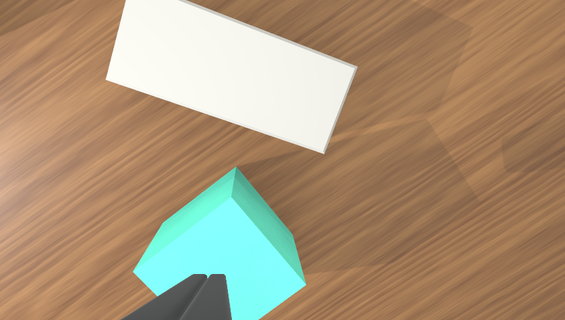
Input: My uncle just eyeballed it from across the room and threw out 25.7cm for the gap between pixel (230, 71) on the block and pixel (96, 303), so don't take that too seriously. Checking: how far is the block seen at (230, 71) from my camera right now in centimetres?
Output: Maybe 14.9cm.
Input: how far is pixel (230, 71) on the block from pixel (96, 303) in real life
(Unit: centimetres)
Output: Estimated: 15.8cm.
